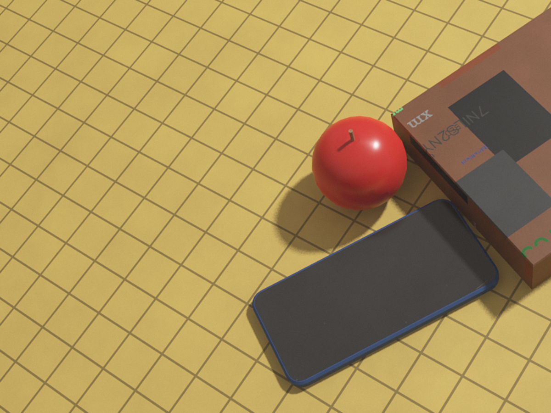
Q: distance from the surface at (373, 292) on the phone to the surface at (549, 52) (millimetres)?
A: About 197 mm.
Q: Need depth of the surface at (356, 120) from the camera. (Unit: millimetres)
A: The depth is 607 mm.
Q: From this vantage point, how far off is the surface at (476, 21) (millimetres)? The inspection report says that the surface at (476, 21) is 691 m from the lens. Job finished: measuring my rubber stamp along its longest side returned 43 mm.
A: Roughly 691 mm. The 691 m figure must have the wrong number or unit.
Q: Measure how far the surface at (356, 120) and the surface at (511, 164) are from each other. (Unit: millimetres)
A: Just about 101 mm.
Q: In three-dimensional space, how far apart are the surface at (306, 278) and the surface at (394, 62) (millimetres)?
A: About 183 mm, straight-line.
